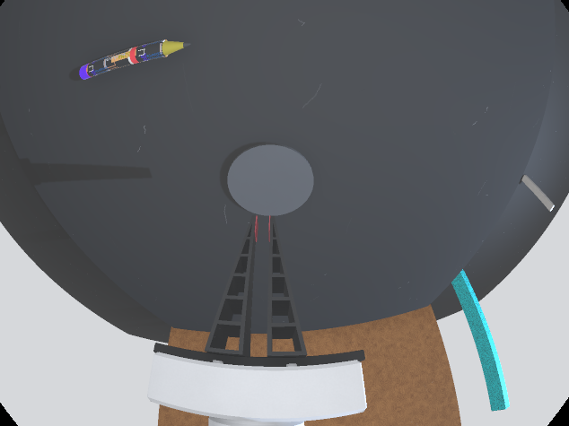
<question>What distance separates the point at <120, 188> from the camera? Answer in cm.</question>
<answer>21.4 cm</answer>
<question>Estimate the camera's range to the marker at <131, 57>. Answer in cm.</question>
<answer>10.9 cm</answer>
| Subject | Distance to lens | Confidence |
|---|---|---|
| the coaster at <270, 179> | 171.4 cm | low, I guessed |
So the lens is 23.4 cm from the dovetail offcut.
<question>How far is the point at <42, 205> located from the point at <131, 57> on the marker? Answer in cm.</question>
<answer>218.1 cm</answer>
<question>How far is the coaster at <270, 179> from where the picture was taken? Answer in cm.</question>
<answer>21.3 cm</answer>
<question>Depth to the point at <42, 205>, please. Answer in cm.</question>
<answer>100.5 cm</answer>
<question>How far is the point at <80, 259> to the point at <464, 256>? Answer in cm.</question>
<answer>287.5 cm</answer>
